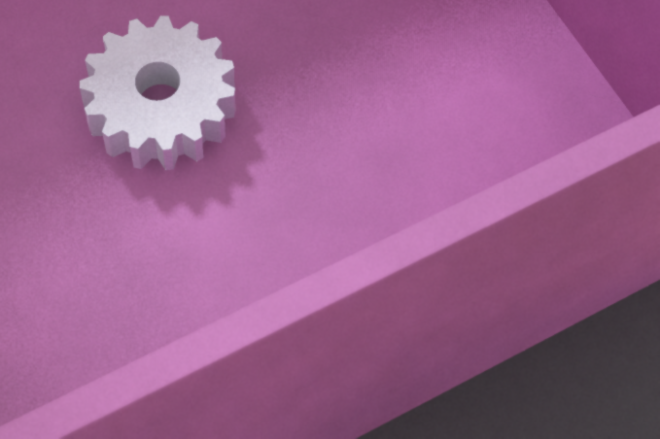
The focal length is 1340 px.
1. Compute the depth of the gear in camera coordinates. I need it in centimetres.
39.6
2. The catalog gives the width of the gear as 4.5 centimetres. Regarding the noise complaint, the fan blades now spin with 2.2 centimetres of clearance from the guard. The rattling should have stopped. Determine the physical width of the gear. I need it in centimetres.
4.5
